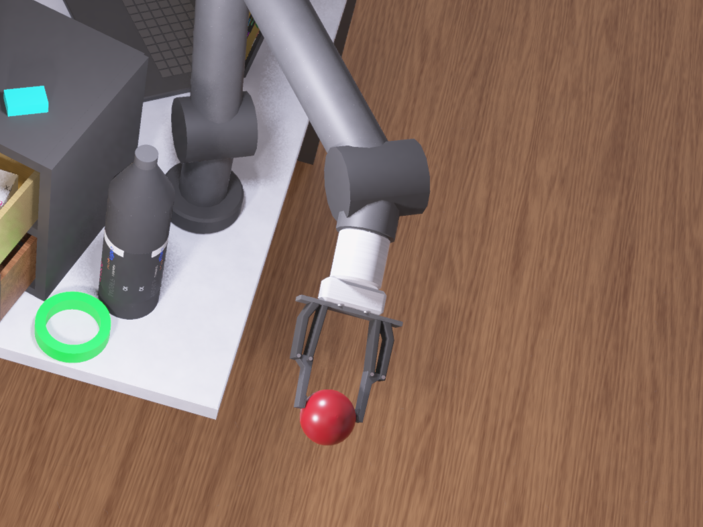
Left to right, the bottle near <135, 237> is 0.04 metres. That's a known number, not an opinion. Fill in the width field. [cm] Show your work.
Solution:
True size ≈ 4.0 cm (as stated)
So the width is 4.0 cm.
